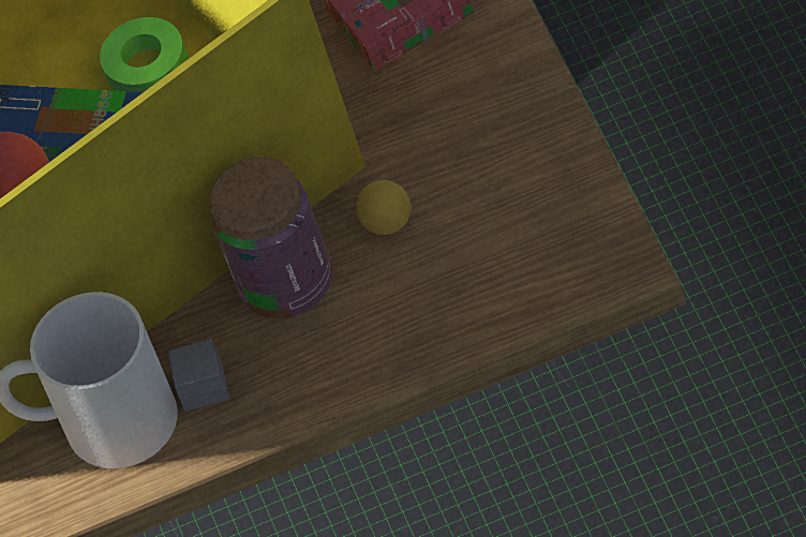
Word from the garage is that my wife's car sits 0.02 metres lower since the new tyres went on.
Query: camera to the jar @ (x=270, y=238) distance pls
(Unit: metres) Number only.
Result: 3.35
